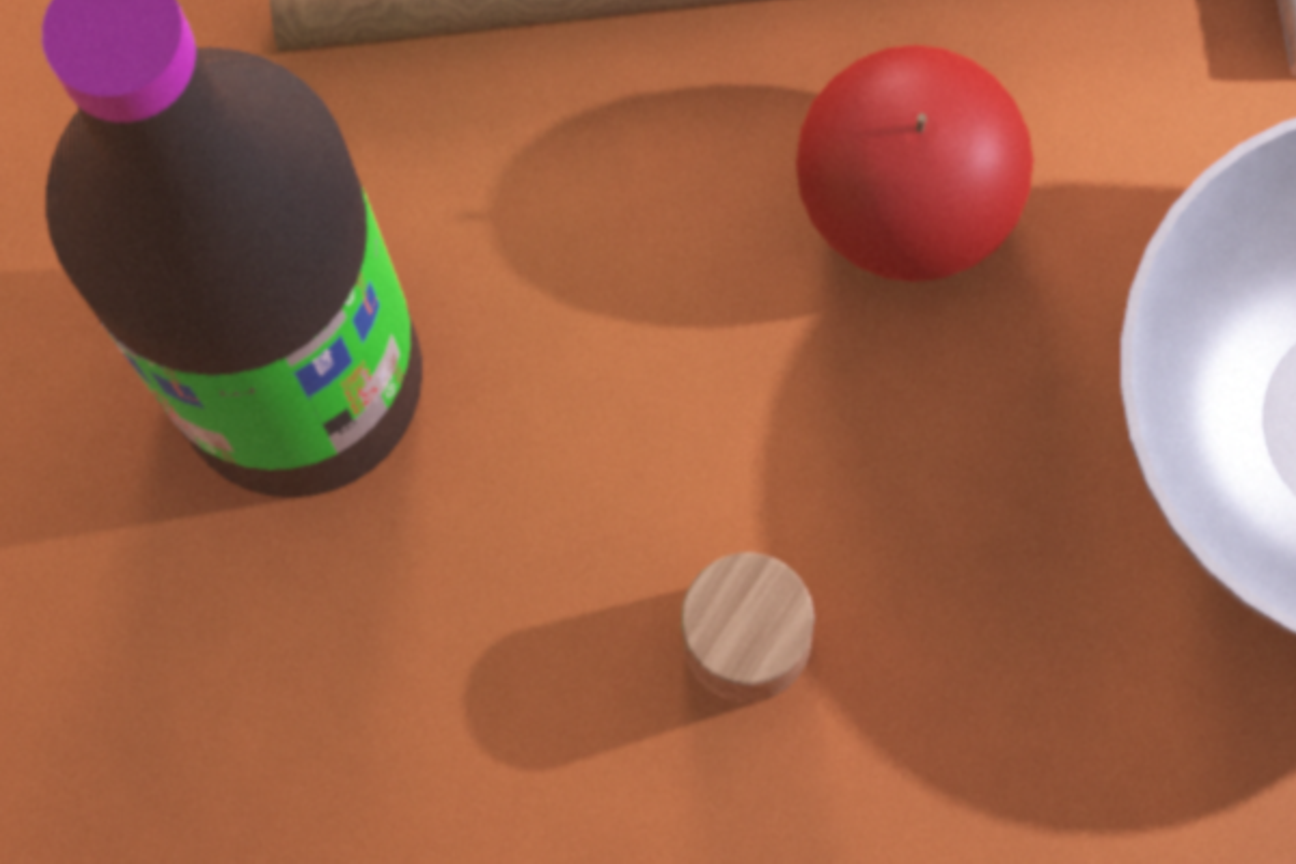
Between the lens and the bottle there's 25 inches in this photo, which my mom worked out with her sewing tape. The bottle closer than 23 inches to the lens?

nope

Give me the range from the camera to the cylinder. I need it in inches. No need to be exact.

30 inches

